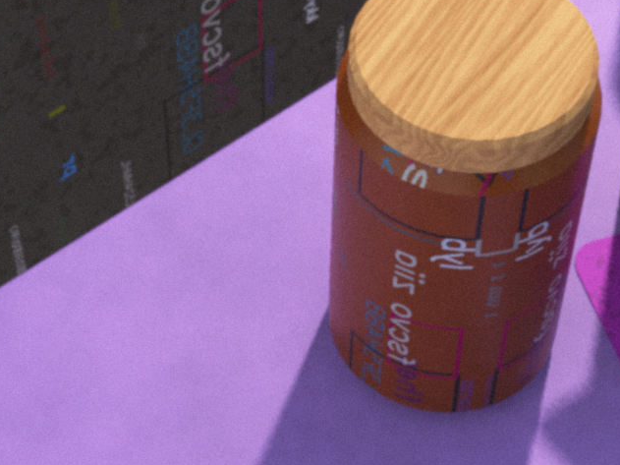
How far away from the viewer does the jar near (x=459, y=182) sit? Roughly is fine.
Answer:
57 cm
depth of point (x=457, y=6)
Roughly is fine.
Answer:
58 cm
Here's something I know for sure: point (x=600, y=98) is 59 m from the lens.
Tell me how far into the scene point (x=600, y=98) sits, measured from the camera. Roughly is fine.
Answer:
59 m can't be right. It looks like about 59 cm.
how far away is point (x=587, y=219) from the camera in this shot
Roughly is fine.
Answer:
72 cm
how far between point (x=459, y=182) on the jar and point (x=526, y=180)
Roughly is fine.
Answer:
2 cm
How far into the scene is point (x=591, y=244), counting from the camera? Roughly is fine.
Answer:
72 cm
